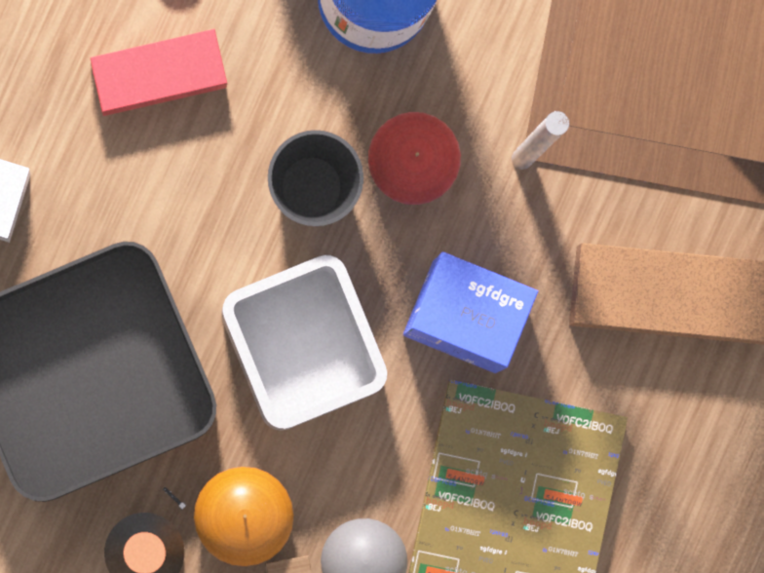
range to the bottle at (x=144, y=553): 350 centimeters
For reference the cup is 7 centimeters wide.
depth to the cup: 358 centimeters
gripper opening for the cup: 7 centimeters
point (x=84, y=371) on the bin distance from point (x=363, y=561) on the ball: 26 centimeters
